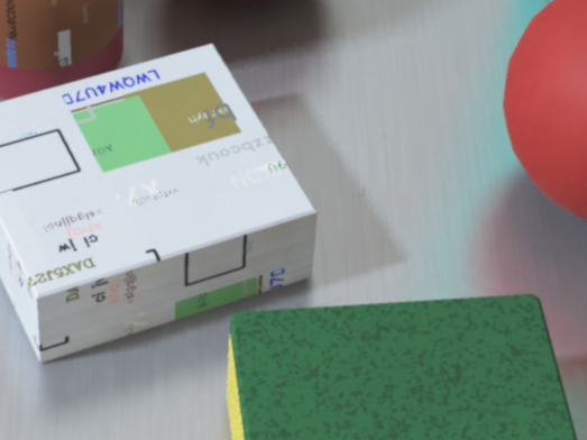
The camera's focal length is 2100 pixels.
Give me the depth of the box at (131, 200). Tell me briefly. The box at (131, 200) sits 0.602 metres from the camera.
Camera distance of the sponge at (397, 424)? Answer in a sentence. The distance between the lens and the sponge at (397, 424) is 0.545 metres.
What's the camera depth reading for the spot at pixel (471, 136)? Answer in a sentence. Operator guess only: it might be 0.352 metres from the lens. Seen from the camera, the spot at pixel (471, 136) lies at a depth of 0.668 metres.
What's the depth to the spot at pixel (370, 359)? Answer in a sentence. Along the camera's viewing axis, the spot at pixel (370, 359) is 0.558 metres out.
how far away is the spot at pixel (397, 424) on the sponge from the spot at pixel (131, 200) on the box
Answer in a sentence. Between the spot at pixel (131, 200) on the box and the spot at pixel (397, 424) on the sponge, the distance is 0.109 metres.
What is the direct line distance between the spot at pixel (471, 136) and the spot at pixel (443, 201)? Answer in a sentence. The segment joining the spot at pixel (471, 136) and the spot at pixel (443, 201) has a length of 0.03 metres.
